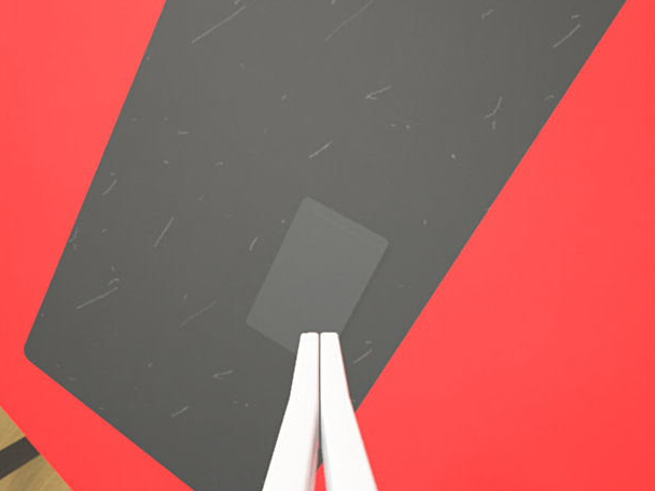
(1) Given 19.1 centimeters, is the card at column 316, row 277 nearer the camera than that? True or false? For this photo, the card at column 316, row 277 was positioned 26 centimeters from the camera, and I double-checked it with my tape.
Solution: false
